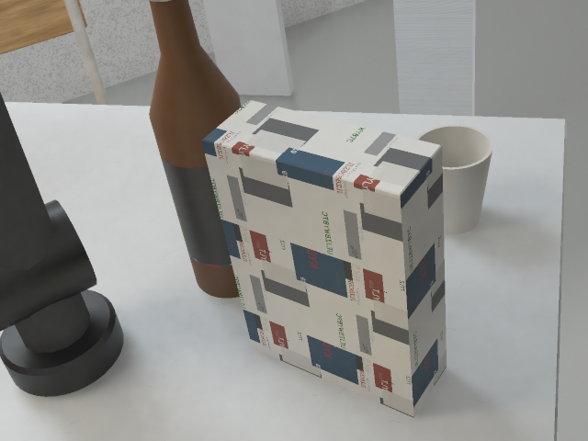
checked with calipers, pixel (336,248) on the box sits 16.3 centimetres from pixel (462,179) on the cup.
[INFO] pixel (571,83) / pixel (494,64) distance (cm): 20.8
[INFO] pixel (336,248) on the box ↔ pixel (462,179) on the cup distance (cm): 16.3
